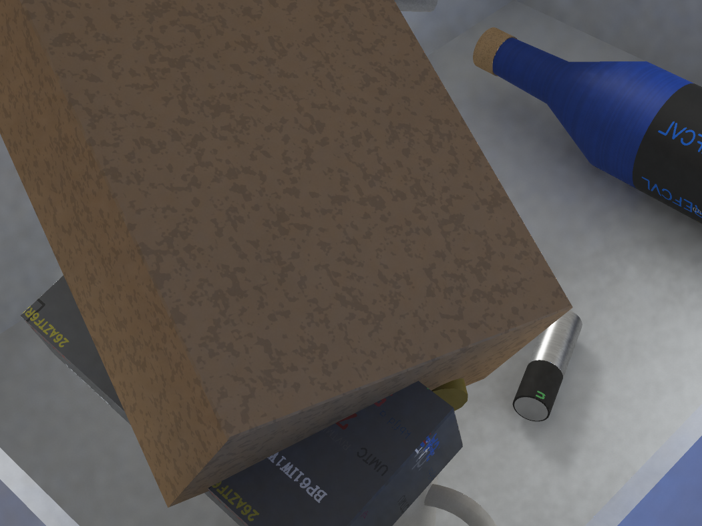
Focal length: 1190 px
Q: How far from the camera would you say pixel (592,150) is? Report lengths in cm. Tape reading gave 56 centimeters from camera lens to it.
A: That's 56 centimeters.
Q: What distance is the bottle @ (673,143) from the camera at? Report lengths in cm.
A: The camera is 53 centimeters from the bottle @ (673,143).
